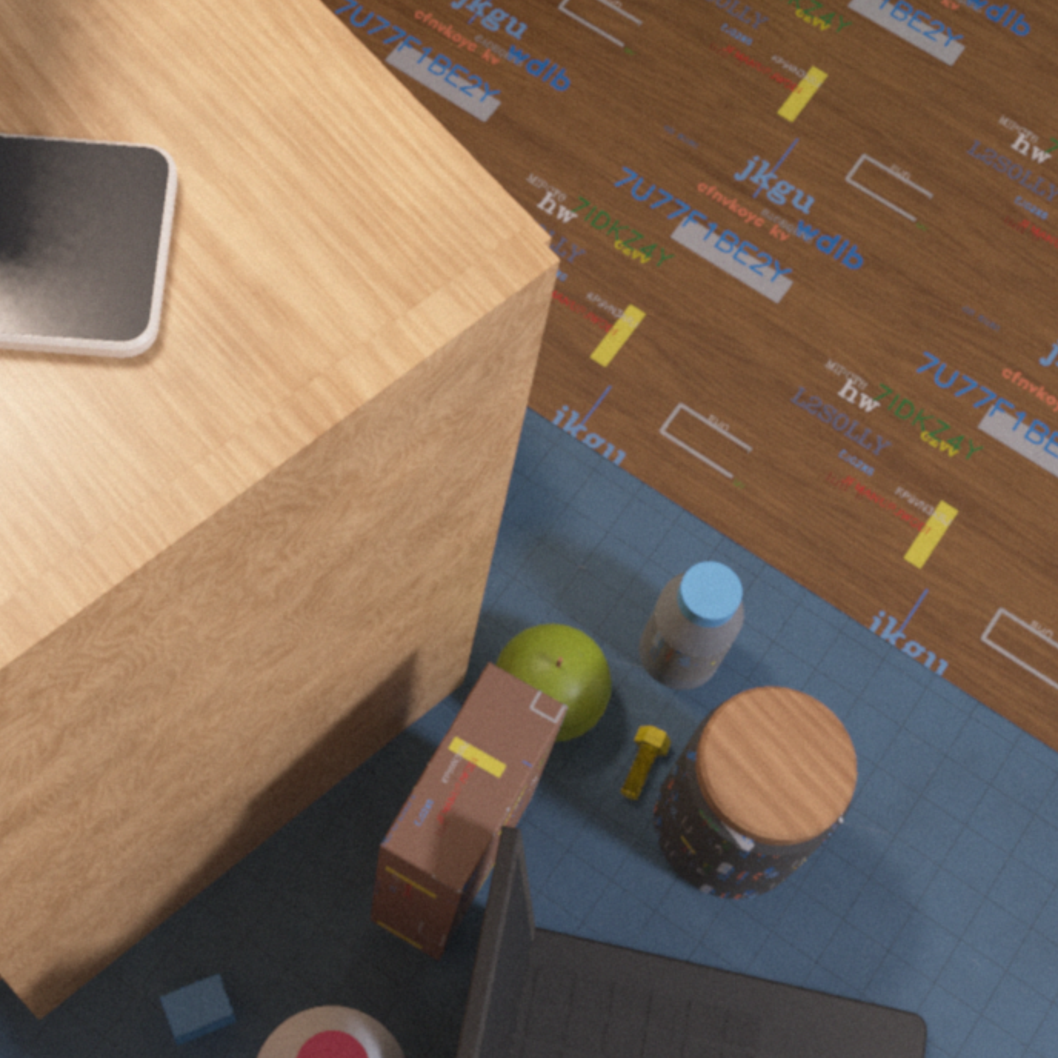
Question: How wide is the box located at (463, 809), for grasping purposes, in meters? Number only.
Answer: 0.04

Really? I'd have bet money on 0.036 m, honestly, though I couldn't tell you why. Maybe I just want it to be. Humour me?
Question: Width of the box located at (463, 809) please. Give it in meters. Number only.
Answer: 0.04

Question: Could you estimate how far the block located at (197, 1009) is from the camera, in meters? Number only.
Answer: 0.958

